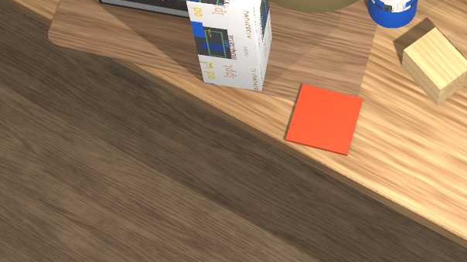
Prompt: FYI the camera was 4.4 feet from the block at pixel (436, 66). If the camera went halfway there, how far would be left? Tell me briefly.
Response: That would be 2.2 feet.

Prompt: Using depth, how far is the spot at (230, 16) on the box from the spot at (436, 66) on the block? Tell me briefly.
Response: 0.9 feet

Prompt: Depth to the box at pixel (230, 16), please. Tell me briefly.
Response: 4 feet.

